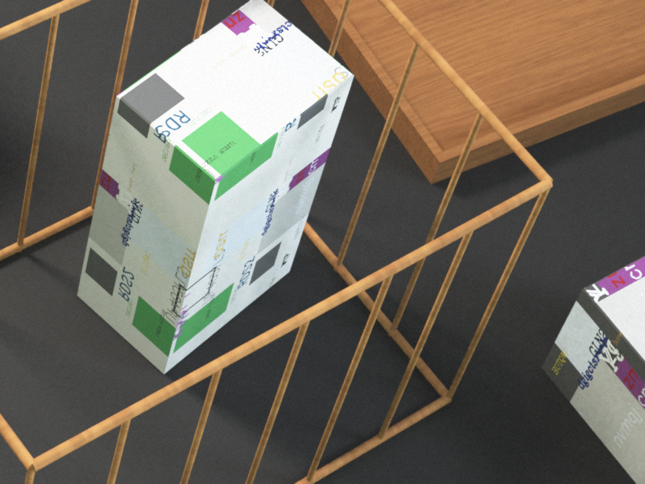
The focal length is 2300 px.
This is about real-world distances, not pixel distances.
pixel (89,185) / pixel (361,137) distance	154 millimeters
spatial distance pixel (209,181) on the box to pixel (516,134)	284 millimeters
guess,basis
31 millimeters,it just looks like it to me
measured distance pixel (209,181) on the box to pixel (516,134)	284 millimeters
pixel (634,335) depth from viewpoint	1113 millimeters
